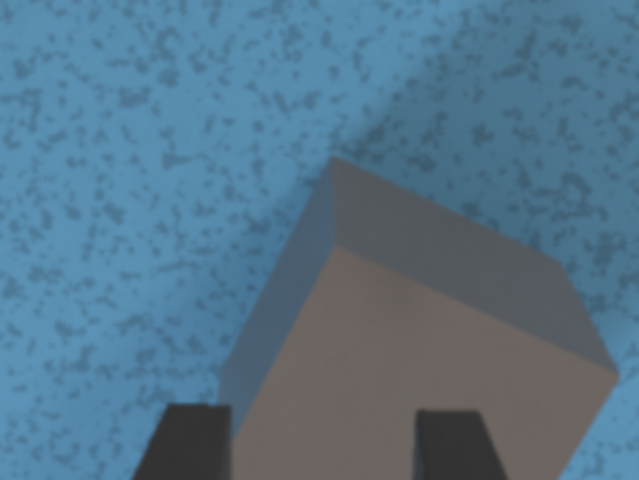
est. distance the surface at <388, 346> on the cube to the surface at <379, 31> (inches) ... 1.9
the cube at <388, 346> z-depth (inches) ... 5.7
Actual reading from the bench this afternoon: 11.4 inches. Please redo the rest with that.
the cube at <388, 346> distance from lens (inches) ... 11.4
